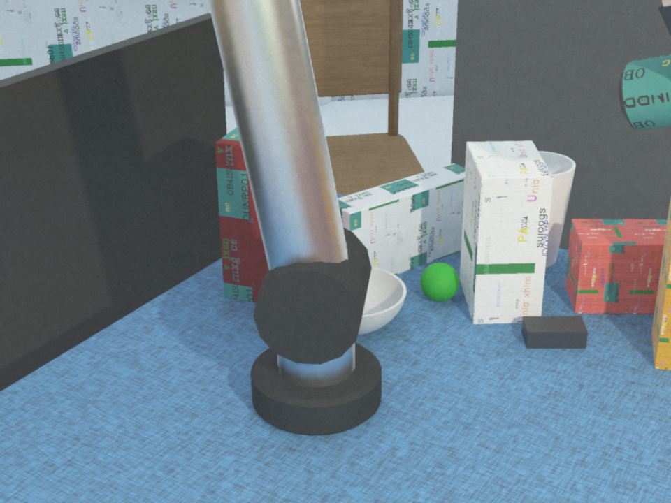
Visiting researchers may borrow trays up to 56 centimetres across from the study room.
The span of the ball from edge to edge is 4 centimetres.
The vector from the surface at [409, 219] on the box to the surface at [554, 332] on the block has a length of 21 centimetres.
